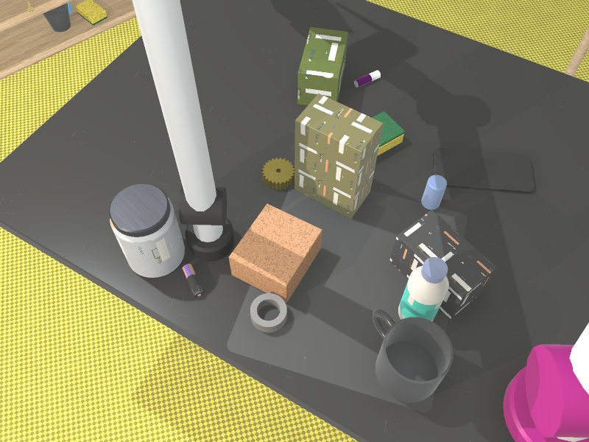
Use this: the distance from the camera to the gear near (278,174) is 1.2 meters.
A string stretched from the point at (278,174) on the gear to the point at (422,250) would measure 0.343 meters.
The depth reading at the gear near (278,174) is 1.2 meters.
